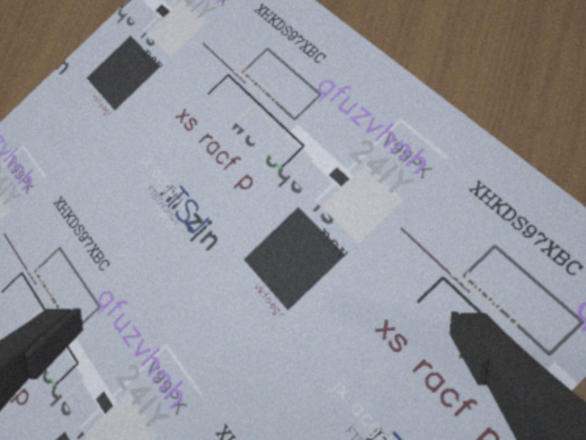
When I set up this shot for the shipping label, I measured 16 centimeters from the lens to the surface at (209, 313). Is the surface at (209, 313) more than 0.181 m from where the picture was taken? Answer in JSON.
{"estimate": false}
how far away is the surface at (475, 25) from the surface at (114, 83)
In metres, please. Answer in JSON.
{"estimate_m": 0.139}
